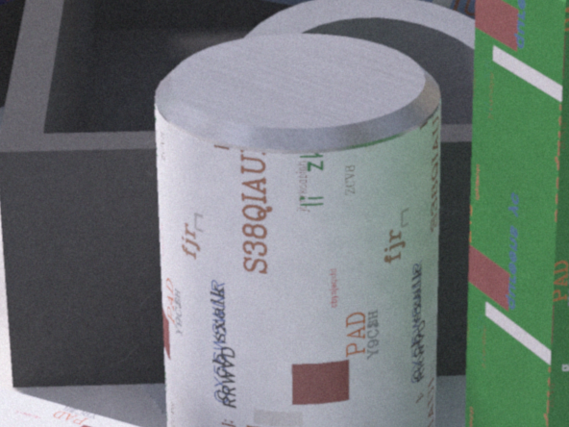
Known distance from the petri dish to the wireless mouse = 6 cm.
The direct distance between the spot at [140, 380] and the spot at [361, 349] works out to 10.5 cm.
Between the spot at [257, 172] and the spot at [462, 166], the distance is 9.9 cm.
